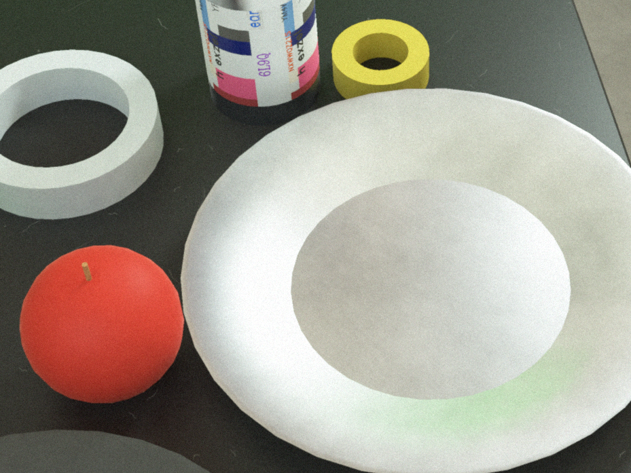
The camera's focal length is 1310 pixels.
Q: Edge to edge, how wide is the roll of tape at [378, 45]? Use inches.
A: Approximately 2.2 inches.
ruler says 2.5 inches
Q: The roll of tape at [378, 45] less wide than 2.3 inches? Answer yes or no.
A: No
